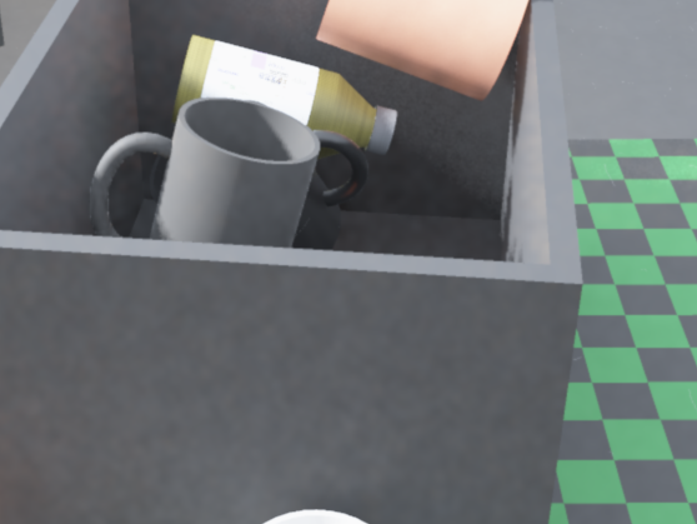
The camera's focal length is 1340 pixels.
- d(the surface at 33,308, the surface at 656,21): 3111 mm.
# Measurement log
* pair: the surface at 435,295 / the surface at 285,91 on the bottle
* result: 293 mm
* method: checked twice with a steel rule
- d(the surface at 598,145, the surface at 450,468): 540 mm.
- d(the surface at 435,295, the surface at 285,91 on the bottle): 293 mm.
